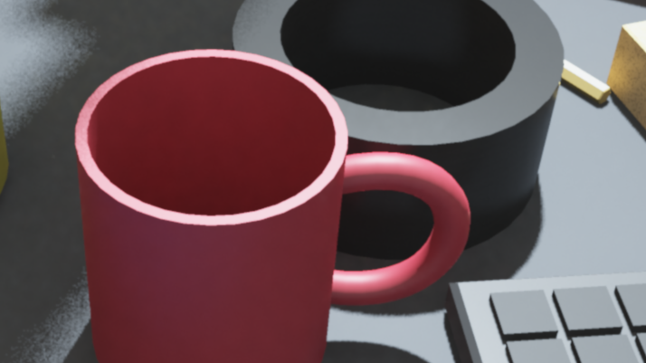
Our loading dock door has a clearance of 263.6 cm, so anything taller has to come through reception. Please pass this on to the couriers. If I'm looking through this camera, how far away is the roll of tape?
approx. 45.7 cm
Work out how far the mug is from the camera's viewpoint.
approx. 31.8 cm
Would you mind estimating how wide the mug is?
approx. 9.3 cm
